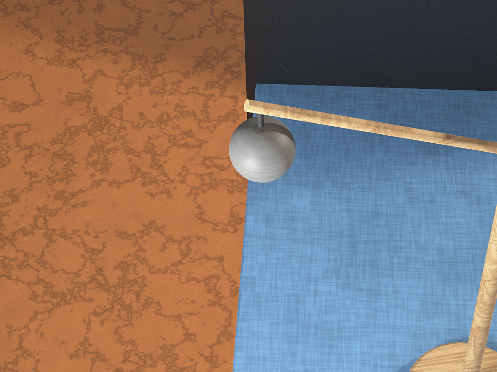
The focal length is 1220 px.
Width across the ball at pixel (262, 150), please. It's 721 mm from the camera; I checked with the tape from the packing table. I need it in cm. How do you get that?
Depth = 72.1 cm, as given
Endpoints: (229, 149), (295, 149)
Apparent size = 295 - 229 = 66 px
True size = depth * apparent size / focal length = 72.1 * 66 / 1220 = 3.9 cm
